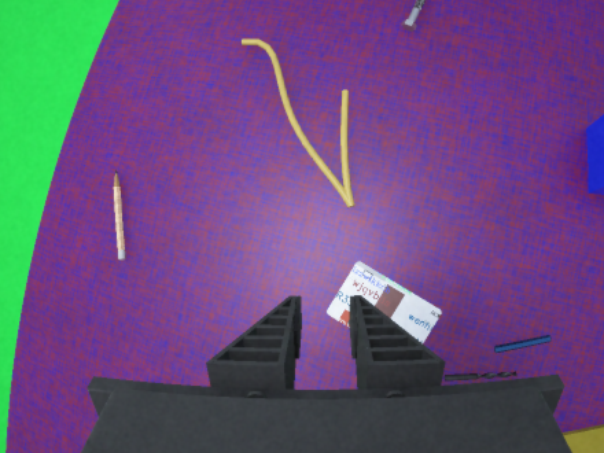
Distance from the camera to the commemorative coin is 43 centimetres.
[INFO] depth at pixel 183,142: 44 centimetres
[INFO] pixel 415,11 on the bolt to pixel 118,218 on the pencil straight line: 36 centimetres
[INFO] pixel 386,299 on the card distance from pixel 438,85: 20 centimetres
